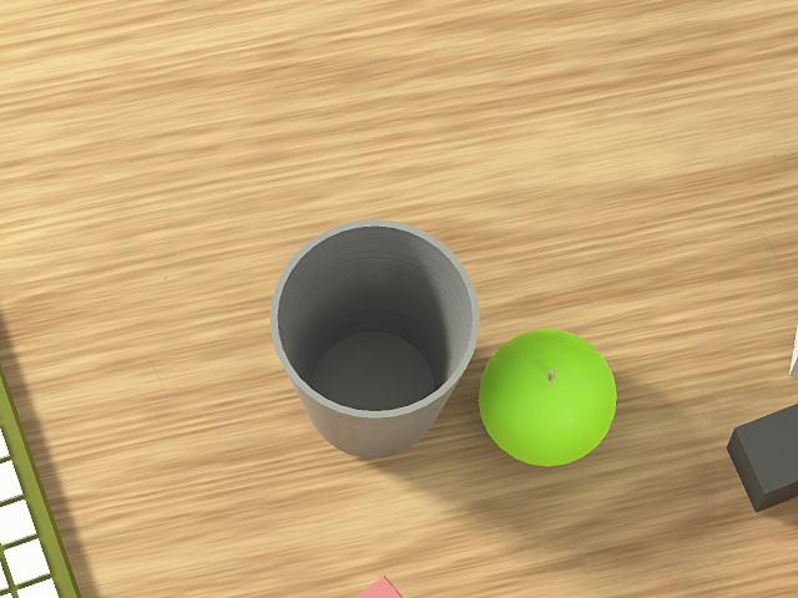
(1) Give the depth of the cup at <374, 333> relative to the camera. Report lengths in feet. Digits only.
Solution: 4.8
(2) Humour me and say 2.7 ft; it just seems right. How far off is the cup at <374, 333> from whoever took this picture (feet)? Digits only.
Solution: 4.8
